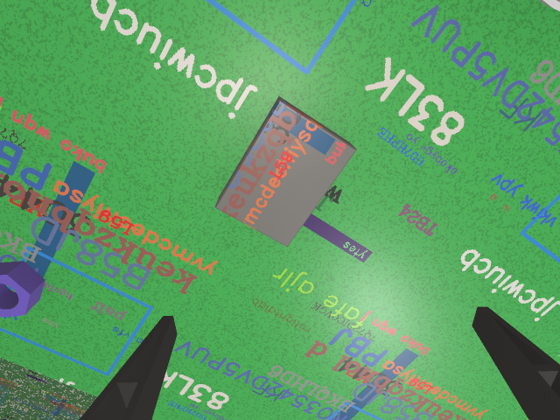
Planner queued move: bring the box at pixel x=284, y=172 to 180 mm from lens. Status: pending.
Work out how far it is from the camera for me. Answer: Approx. 197 mm
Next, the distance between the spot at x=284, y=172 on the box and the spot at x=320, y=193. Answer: Approx. 24 mm
